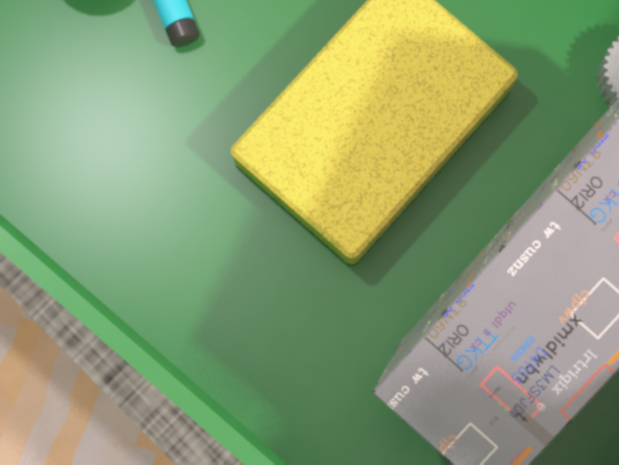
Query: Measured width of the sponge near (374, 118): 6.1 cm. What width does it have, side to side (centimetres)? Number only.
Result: 6.1
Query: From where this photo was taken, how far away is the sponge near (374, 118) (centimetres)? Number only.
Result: 53
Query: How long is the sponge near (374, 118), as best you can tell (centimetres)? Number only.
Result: 9.3
